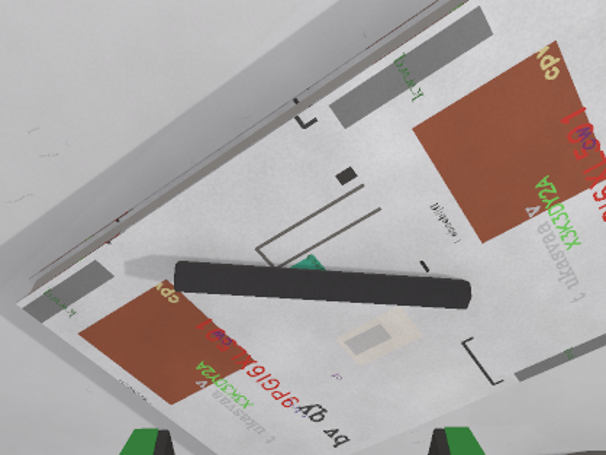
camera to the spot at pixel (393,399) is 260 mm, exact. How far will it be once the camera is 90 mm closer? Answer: It works out to 170 mm.
